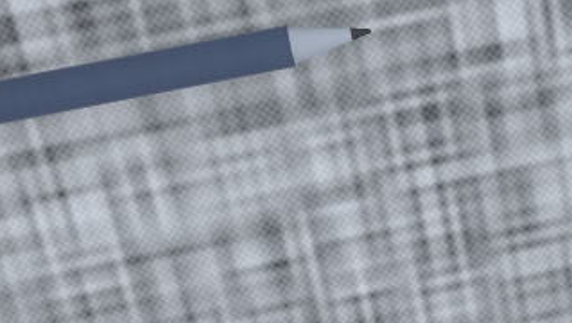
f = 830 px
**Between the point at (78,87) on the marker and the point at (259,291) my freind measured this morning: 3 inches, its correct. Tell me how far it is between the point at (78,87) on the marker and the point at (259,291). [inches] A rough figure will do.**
3 inches

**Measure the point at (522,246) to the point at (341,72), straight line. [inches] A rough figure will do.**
3 inches

